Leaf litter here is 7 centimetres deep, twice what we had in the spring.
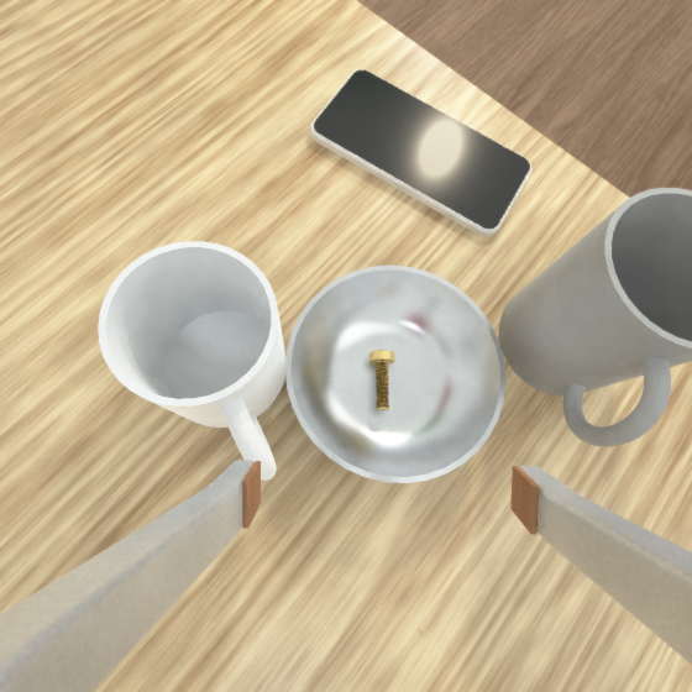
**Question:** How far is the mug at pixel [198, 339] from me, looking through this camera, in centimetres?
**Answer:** 26.8 centimetres

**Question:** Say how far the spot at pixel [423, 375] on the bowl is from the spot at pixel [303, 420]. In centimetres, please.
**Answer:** 8.5 centimetres

